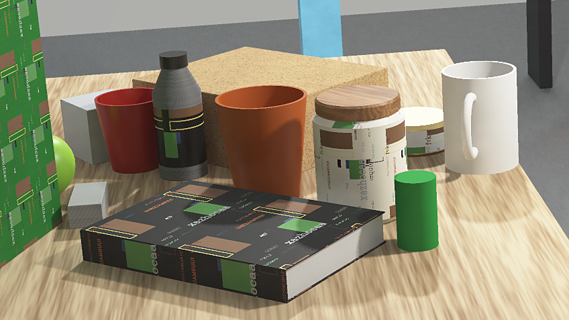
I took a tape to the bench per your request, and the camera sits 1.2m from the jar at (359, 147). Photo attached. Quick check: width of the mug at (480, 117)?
0.07m wide.
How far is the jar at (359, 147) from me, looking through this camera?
The camera is 1.2m from the jar at (359, 147).
